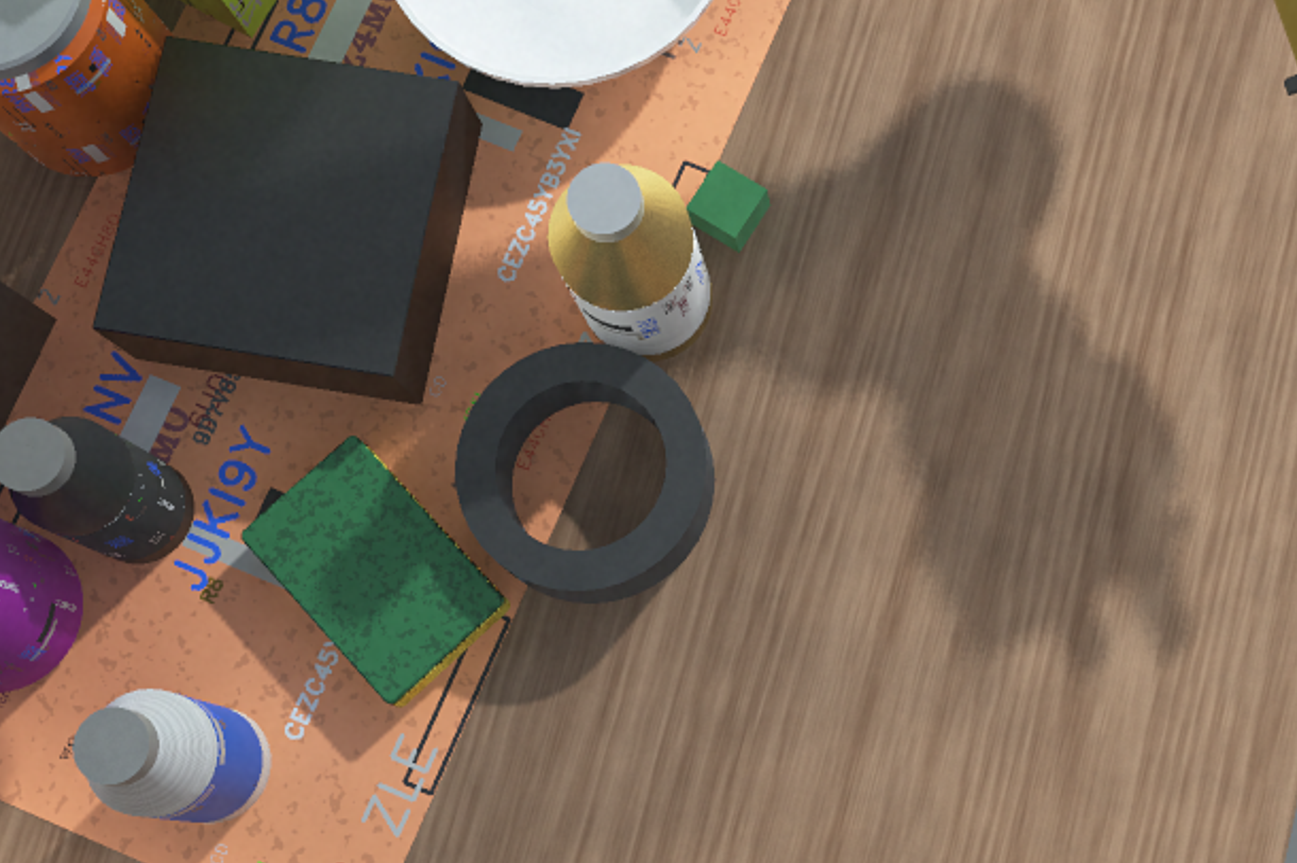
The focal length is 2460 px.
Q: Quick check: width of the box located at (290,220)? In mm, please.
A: approximately 147 mm
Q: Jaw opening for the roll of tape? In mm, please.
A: approximately 117 mm
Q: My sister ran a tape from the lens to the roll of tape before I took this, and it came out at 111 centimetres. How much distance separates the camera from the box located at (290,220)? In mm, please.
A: approximately 1101 mm
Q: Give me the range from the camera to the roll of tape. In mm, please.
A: 1110 mm
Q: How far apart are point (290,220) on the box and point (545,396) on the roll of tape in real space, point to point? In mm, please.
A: approximately 138 mm
